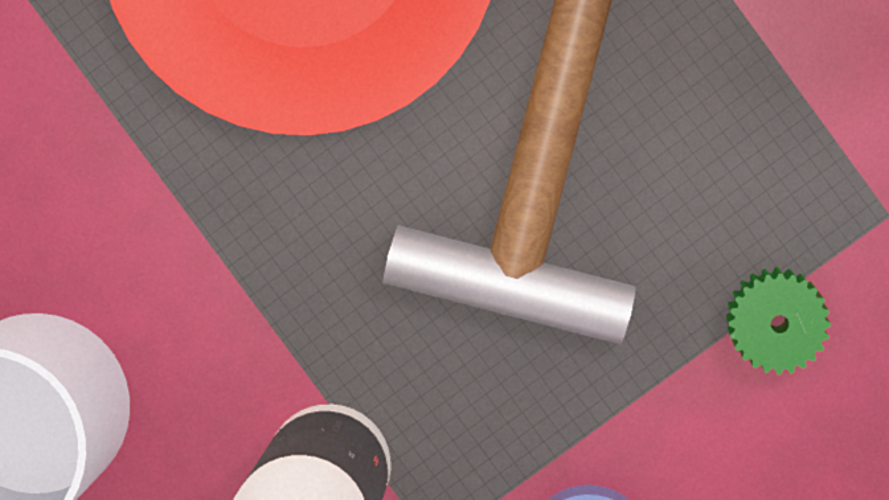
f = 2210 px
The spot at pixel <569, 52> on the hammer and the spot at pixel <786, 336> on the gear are 160 millimeters apart.
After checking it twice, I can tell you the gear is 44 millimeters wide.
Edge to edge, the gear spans 44 millimeters.
